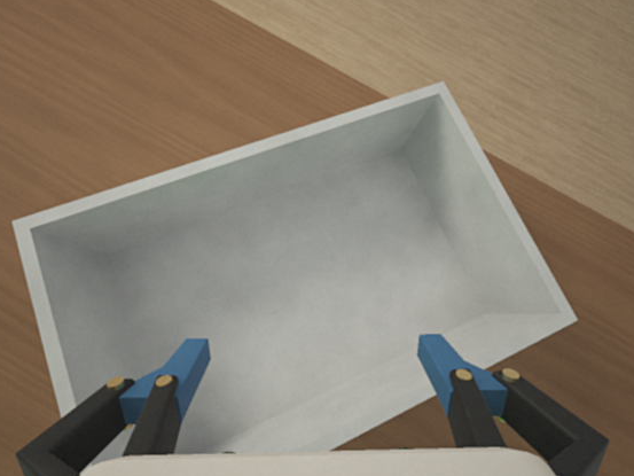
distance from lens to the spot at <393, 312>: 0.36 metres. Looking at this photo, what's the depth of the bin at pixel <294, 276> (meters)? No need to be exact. 0.36
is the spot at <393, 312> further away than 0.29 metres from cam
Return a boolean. true
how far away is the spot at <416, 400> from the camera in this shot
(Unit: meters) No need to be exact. 0.24
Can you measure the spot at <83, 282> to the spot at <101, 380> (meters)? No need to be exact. 0.09
